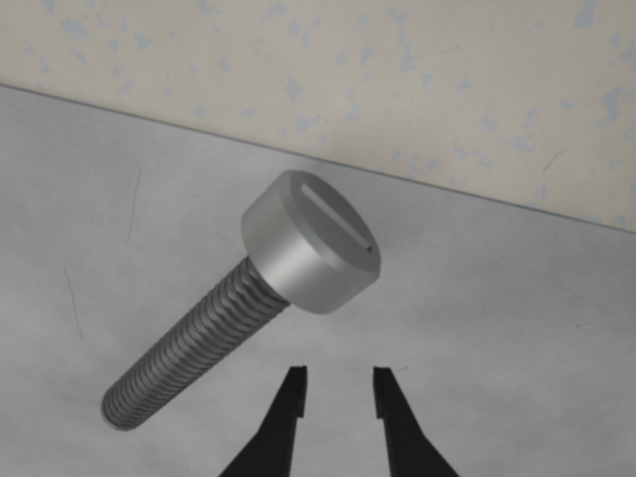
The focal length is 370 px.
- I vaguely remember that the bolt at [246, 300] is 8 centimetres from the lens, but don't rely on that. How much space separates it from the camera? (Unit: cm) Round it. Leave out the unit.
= 10
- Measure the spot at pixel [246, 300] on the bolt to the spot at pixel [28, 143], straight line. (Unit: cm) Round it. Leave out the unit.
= 8
